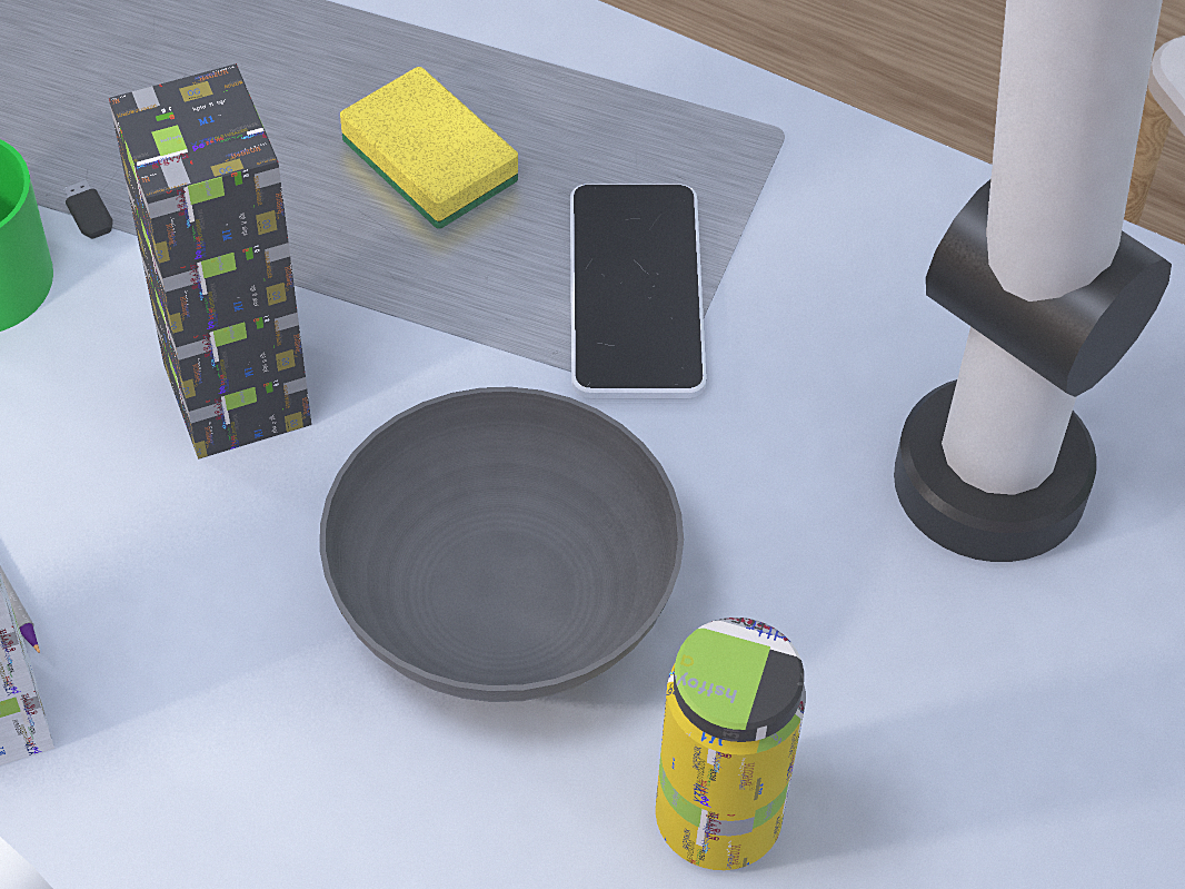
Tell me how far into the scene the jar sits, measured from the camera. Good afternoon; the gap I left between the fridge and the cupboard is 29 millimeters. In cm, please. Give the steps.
Actual size ≈ 5.9 cm
Opposite edges: (662, 730), (793, 756)
Apparent size = √((793 − 662)² + (756 − 730)²) = 134 px
Focal length ≈ 2330 px
Distance from the camera = focal length × actual size ÷ apparent size = 2330 × 5.9 ÷ 134 = 102.6 cm
